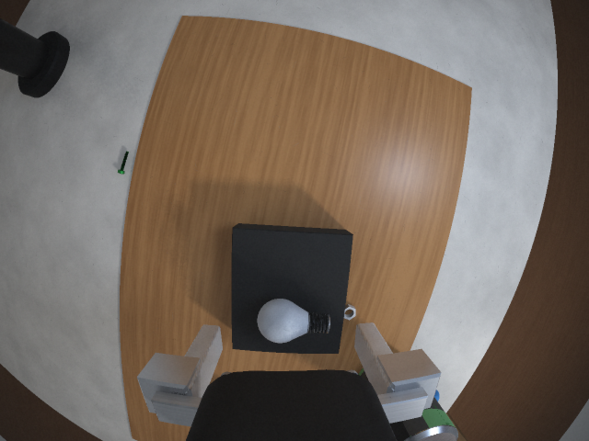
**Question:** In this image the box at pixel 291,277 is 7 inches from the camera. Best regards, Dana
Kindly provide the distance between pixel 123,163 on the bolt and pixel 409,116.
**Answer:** 9 inches

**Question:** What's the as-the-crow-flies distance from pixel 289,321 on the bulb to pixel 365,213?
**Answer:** 4 inches

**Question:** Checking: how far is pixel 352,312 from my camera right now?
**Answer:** 8 inches

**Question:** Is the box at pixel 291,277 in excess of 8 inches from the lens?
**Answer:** no

